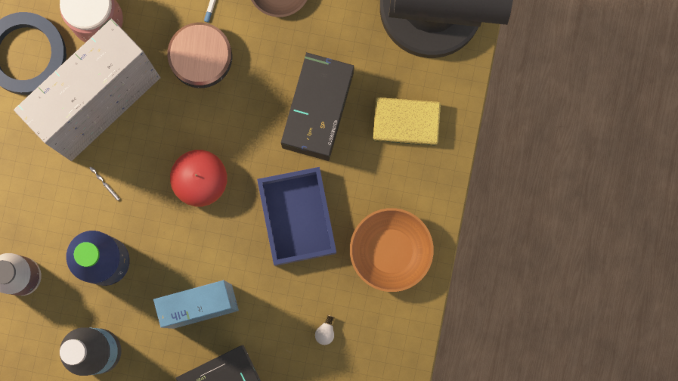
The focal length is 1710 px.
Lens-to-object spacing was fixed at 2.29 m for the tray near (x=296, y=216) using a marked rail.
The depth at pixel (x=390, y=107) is 2.28 m.
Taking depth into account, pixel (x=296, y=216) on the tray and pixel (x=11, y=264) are 0.38 m apart.
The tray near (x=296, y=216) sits 2.29 m from the camera.
